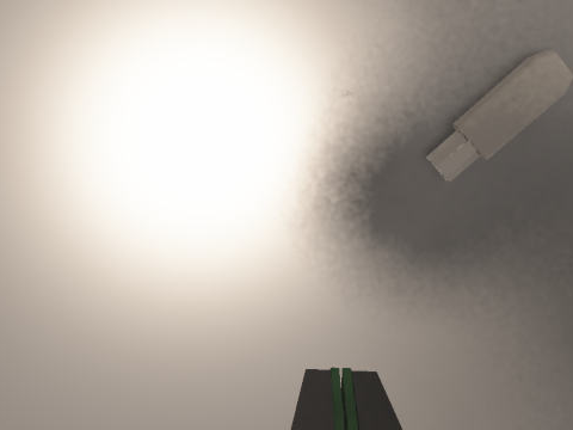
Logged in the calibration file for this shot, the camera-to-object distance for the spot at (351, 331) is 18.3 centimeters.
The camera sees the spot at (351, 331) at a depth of 18.3 centimeters.
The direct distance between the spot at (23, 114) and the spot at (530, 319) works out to 18.1 centimeters.
